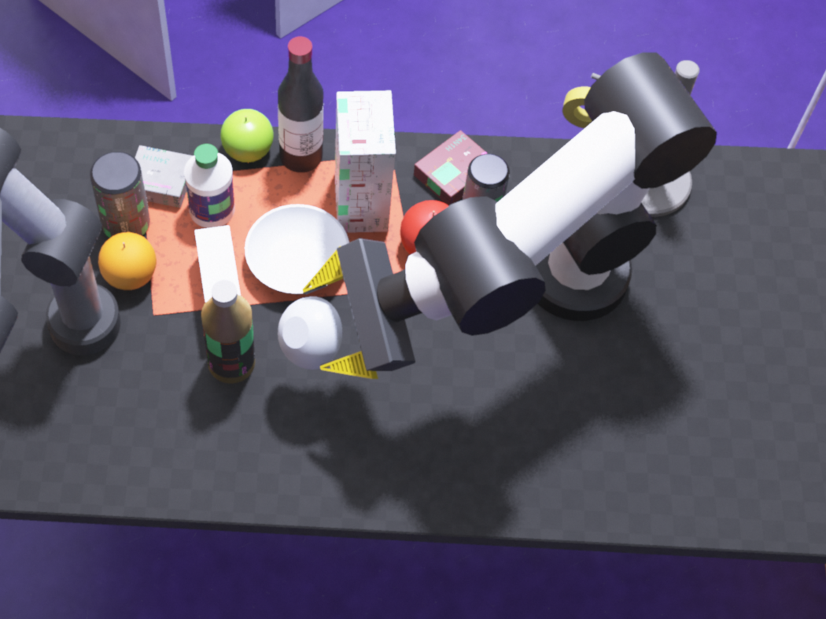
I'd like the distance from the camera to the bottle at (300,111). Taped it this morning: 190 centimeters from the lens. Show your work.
Depth ≈ 190.0 cm (your figure)
No estimate is needed, so the answer is 190.0 cm.
